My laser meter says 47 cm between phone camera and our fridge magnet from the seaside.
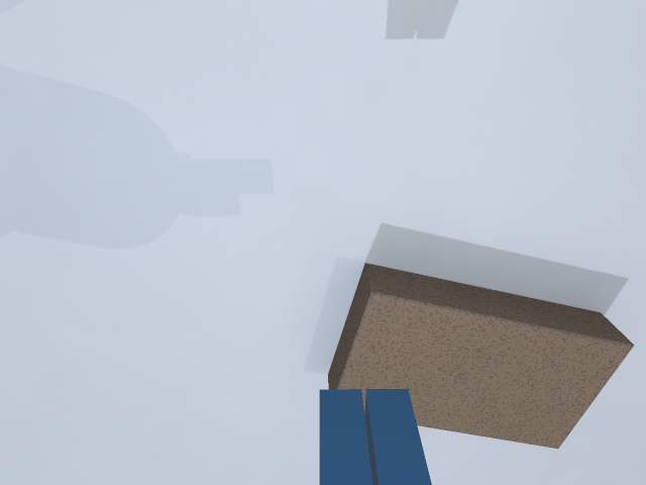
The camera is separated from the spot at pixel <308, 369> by 23.6 cm.
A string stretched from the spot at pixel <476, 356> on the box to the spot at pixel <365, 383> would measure 5.5 cm.
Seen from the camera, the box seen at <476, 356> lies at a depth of 19.7 cm.
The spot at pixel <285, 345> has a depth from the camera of 22.8 cm.
